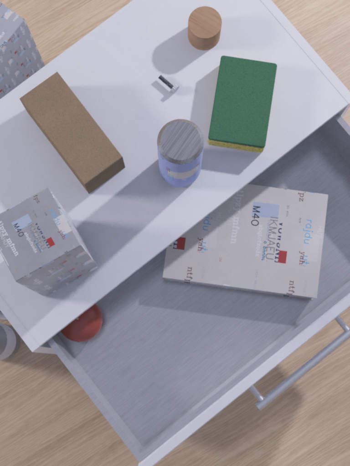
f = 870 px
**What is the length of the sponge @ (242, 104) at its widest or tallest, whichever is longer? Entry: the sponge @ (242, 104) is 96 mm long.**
96 mm

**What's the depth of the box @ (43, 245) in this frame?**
746 mm

